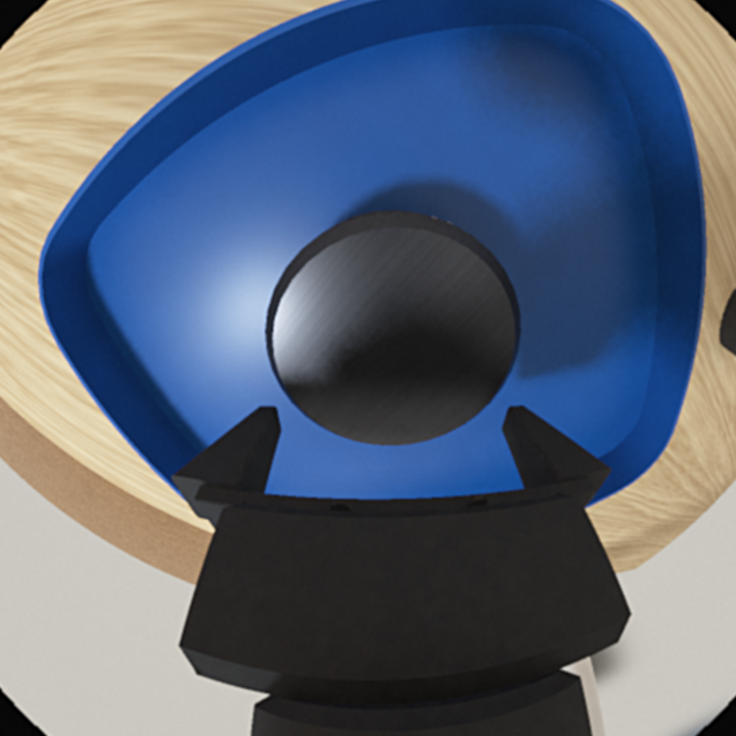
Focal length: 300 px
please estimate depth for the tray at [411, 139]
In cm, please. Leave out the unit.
8.7

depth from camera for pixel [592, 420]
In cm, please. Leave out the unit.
15.3

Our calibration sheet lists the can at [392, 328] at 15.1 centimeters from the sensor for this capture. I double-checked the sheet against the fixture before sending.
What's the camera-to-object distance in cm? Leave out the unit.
15.1

